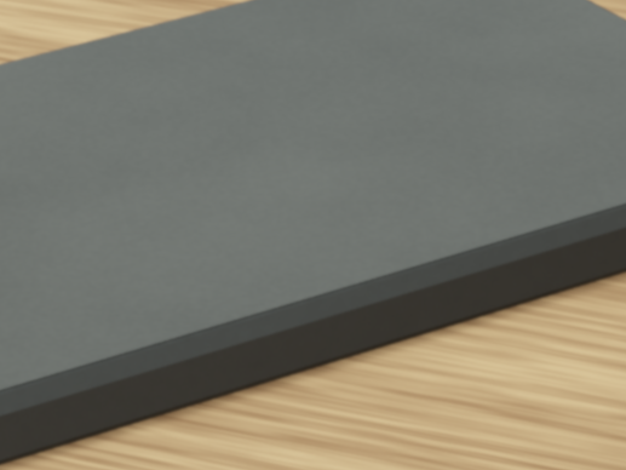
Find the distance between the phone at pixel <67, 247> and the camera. About 45.2 cm
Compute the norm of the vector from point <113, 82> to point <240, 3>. About 2.8 cm
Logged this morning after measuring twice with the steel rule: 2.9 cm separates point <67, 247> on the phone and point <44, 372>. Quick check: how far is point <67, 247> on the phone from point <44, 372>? 2.9 cm
